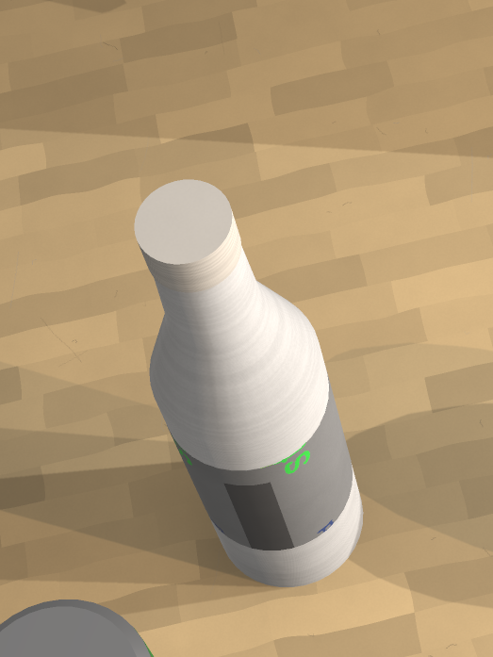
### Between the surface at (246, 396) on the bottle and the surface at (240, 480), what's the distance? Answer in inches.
2 inches

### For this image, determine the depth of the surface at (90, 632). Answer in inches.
24 inches

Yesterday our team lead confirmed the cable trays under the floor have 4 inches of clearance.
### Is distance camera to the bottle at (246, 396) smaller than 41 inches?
yes

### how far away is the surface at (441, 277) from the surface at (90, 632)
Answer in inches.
10 inches

